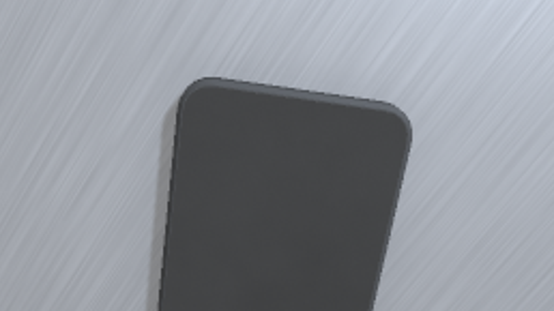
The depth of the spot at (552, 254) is 0.226 m.
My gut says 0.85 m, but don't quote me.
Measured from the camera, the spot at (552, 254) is 0.226 m away.
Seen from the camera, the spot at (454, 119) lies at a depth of 0.213 m.
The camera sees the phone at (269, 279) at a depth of 0.216 m.
